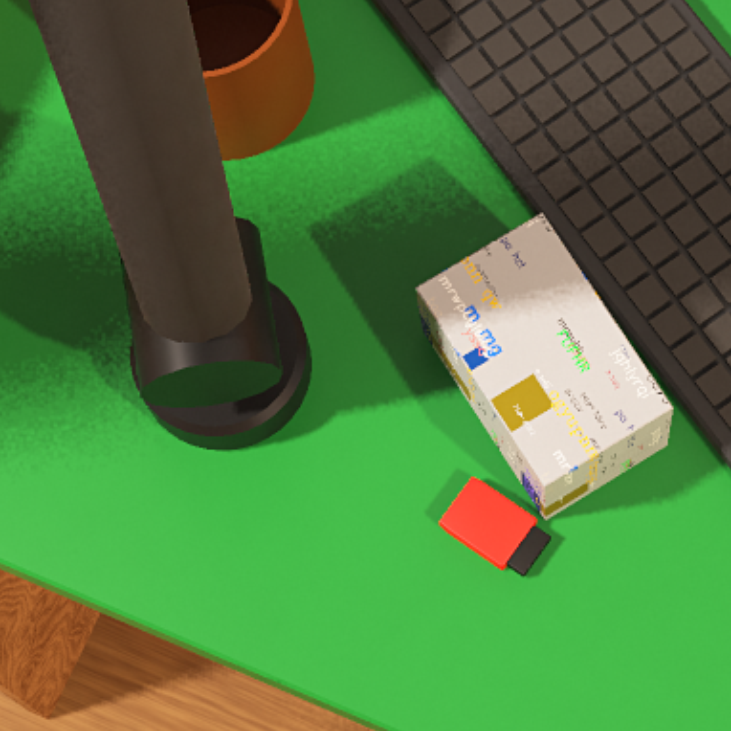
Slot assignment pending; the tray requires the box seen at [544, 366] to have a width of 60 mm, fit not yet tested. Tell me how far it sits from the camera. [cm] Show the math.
True size ≈ 7.8 cm
Edge pixels: (475, 409), (613, 319)
Size in the image = sqrt((613 - 475)^2 + (409 - 319)^2) = 165 px
Focal length ≈ 2440 px
Depth = focal length * true size / size in the image = 2440 * 7.8 / 165 = 115.3 cm
